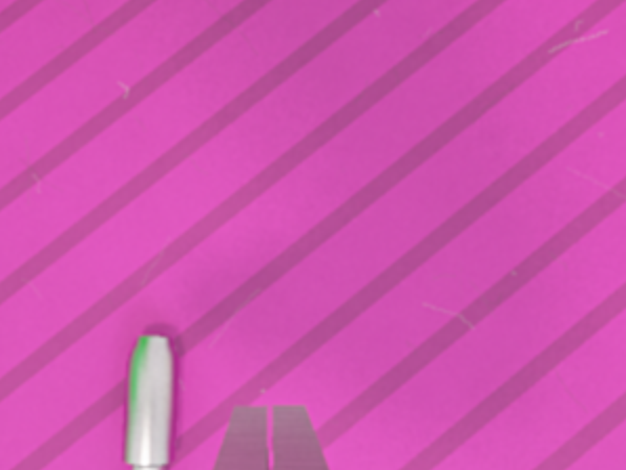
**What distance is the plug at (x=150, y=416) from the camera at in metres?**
0.204

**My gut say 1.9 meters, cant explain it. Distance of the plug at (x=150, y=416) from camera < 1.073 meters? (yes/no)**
yes

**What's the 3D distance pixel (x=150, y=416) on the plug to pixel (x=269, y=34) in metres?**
0.131

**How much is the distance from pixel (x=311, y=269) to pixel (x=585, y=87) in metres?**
0.109

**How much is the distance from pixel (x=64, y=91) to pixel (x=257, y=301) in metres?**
0.097

